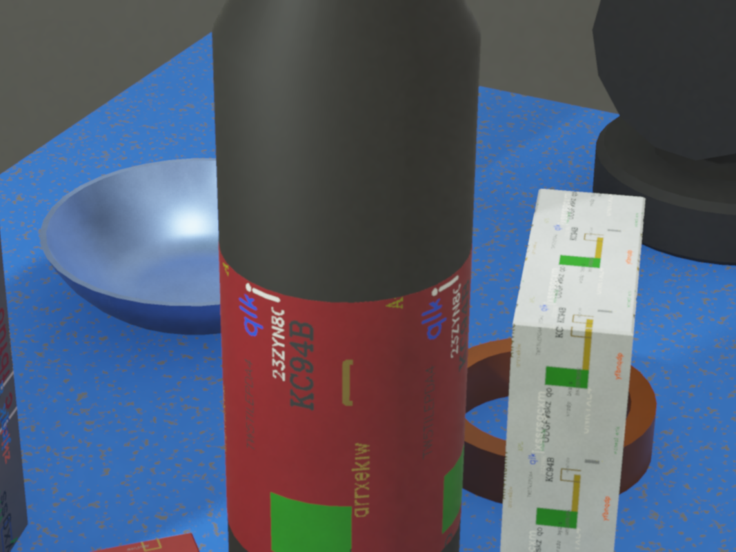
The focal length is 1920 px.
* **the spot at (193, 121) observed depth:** 112 cm
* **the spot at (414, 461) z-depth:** 67 cm
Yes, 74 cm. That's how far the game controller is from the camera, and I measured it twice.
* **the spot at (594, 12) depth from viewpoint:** 362 cm
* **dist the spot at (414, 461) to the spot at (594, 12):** 303 cm
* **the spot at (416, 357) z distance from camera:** 65 cm
